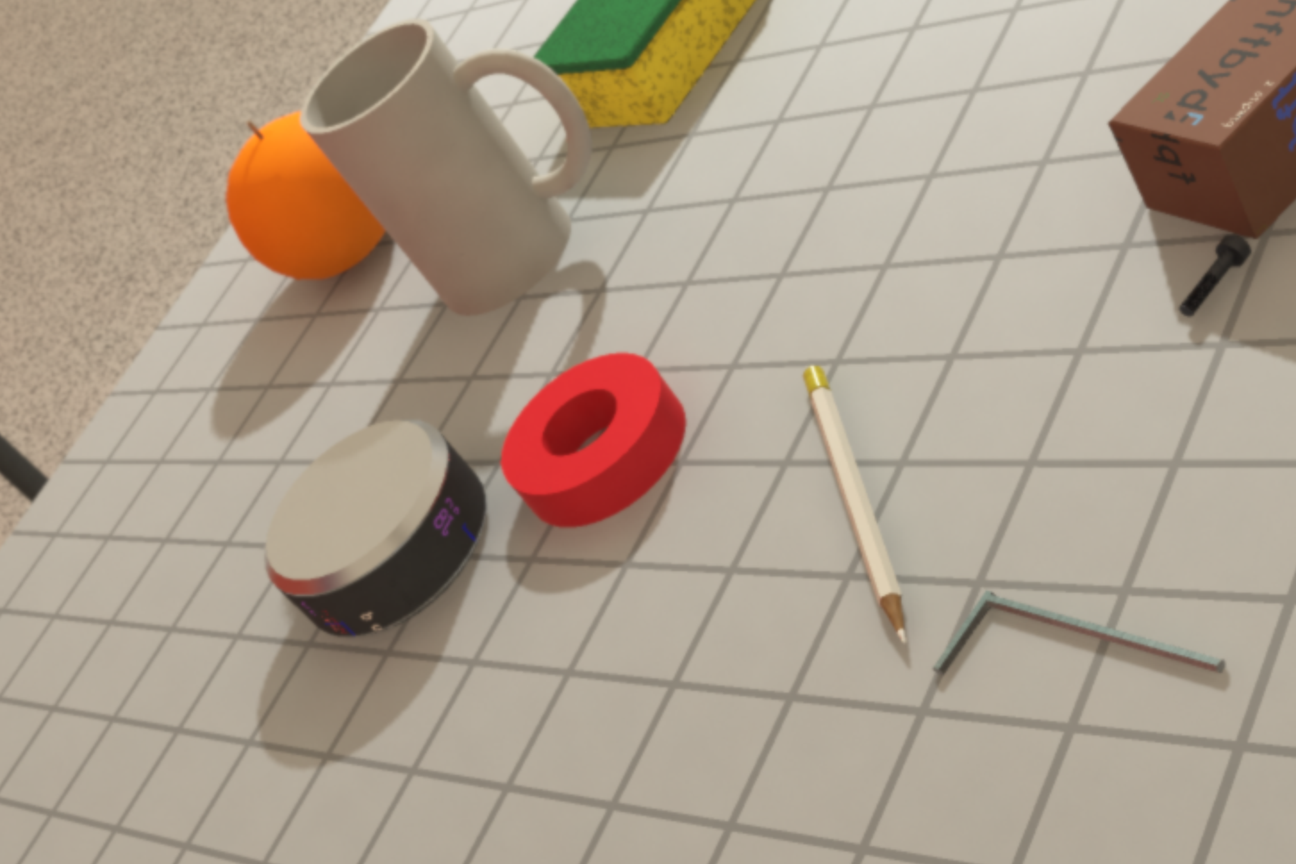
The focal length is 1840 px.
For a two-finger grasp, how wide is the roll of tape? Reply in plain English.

Measured across, the roll of tape comes to 6.5 centimeters.

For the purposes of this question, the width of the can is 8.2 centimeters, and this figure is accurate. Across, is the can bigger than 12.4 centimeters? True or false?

false

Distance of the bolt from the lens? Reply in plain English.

The depth of the bolt is 55.7 centimeters.

